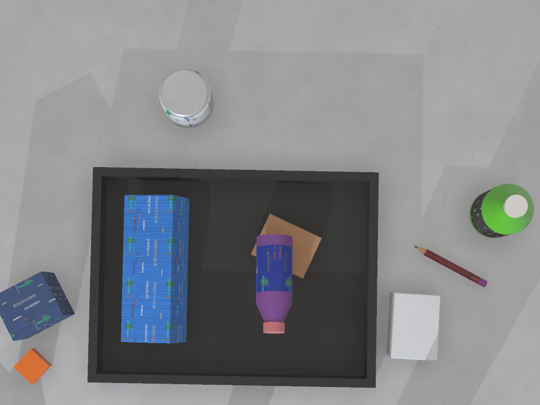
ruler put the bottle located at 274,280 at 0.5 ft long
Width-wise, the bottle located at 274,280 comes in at 0.2 ft.
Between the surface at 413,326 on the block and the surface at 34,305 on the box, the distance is 1.9 ft.
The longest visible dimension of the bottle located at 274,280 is 0.5 ft.
